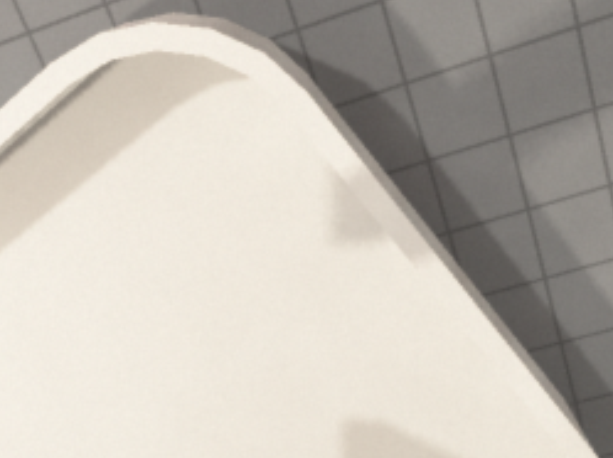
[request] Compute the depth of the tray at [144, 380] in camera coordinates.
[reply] 19.7 cm
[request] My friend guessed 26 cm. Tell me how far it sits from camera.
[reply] 19.7 cm
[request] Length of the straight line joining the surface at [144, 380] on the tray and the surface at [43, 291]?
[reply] 3.9 cm
